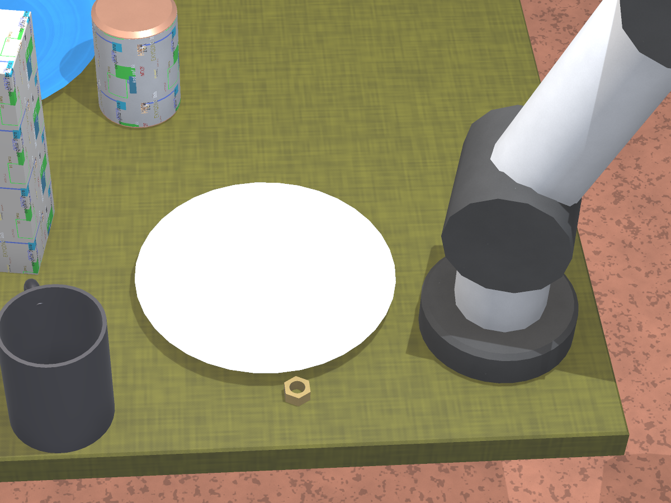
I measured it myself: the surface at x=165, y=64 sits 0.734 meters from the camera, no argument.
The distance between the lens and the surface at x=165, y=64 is 0.734 meters.
